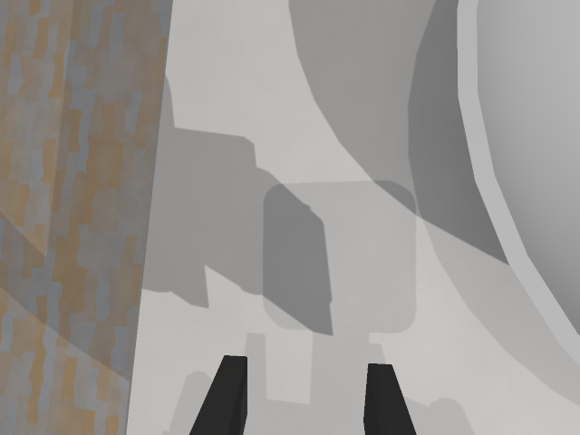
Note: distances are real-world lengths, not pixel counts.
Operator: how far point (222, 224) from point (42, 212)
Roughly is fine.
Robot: ~127 centimeters.
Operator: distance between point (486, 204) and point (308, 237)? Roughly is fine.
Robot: ~7 centimeters.
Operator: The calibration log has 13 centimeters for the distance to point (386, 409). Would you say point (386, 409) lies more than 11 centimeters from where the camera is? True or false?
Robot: True.
